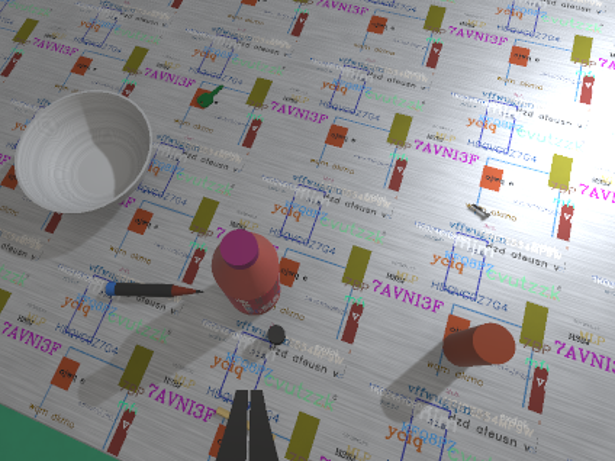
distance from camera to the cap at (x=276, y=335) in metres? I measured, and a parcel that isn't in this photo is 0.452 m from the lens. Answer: 0.413
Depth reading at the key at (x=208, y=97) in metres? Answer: 0.543
